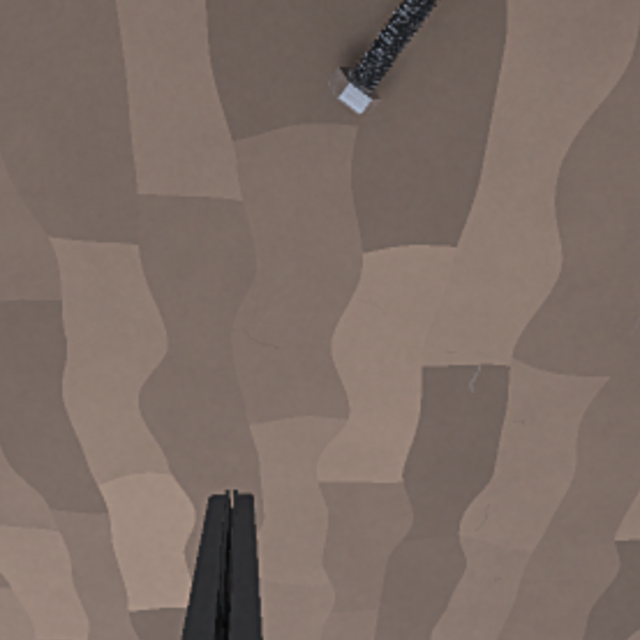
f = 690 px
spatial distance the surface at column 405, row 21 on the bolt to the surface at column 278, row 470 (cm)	18
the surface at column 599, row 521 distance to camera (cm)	31
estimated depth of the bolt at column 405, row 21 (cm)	18
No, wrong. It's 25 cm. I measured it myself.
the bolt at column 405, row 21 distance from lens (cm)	25
